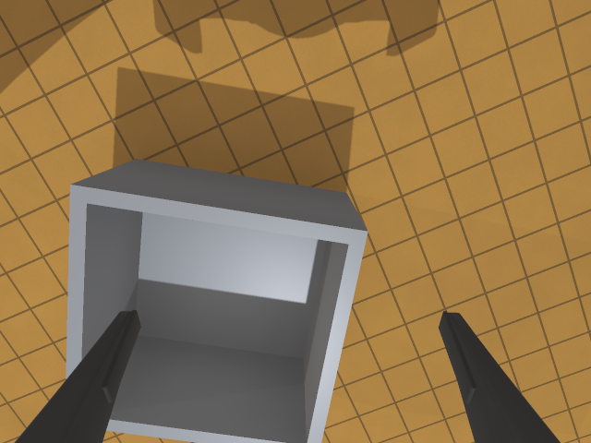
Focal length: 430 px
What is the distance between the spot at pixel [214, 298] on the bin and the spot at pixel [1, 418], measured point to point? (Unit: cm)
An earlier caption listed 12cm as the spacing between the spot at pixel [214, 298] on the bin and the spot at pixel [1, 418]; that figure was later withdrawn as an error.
15.8 centimetres

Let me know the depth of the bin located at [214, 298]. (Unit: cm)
23.9 centimetres

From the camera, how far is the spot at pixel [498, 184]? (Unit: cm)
22.5 centimetres

